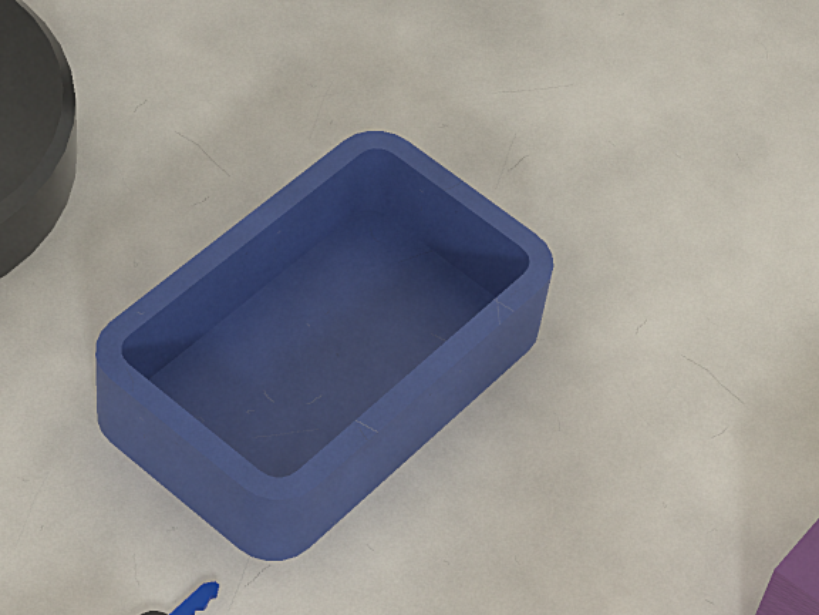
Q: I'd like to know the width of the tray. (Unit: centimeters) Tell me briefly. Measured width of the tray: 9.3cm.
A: 9.3cm
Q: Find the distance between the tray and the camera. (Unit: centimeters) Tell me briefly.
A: 76.5cm from the camera.
